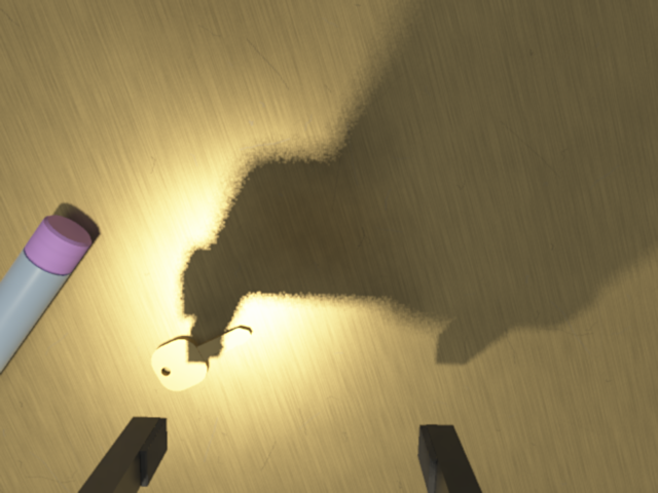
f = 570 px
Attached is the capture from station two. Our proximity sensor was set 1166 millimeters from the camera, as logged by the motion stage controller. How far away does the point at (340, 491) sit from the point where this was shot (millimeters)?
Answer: 237 millimeters
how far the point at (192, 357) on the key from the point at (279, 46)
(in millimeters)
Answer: 121 millimeters
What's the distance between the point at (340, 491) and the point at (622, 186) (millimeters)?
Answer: 164 millimeters
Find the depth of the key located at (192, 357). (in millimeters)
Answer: 221 millimeters
